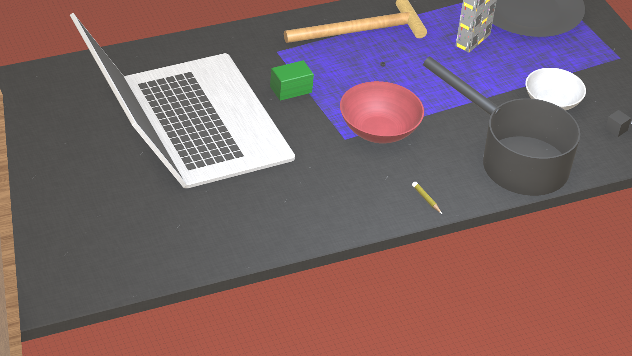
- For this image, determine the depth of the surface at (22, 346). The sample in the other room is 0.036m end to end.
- Around 3.46m
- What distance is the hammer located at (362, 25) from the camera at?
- Around 3.3m
